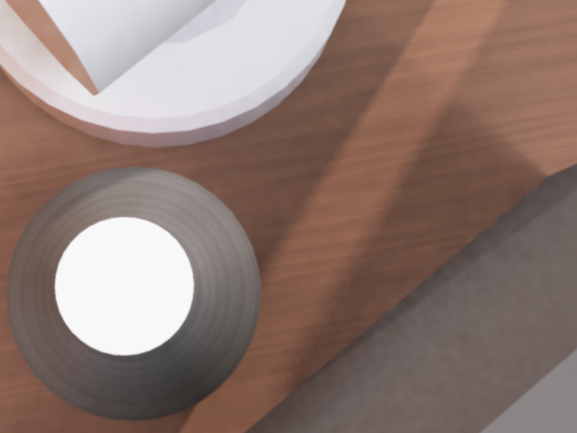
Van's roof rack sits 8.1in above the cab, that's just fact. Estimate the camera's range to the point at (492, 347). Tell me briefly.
The distance between the lens and the point at (492, 347) is 8.1in.
